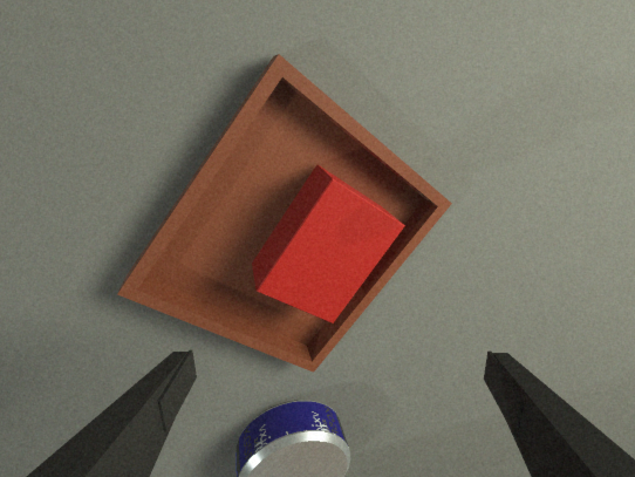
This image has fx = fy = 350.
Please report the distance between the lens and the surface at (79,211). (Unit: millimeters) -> 187 mm
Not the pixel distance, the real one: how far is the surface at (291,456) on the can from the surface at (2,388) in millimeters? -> 182 mm
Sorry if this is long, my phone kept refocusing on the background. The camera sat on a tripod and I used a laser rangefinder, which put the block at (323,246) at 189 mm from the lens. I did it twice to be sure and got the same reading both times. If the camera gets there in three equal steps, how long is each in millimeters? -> 63 mm
